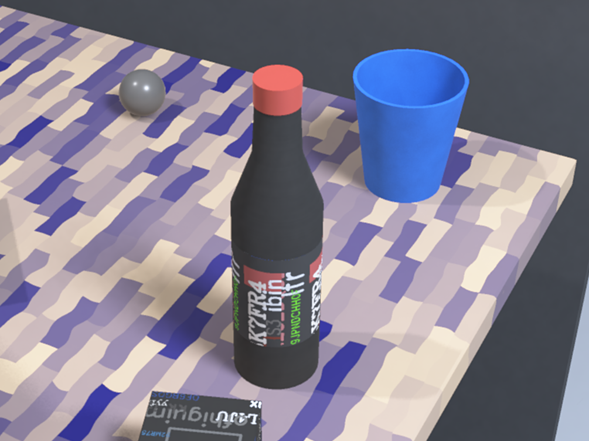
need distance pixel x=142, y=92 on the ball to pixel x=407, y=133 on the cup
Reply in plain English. Looks like 26.2 cm.
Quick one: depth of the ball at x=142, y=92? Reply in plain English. 109.3 cm from the camera.
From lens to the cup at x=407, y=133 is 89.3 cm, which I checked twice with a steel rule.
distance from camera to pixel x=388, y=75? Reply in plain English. 94.8 cm.
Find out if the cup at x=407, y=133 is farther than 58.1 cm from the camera Yes.
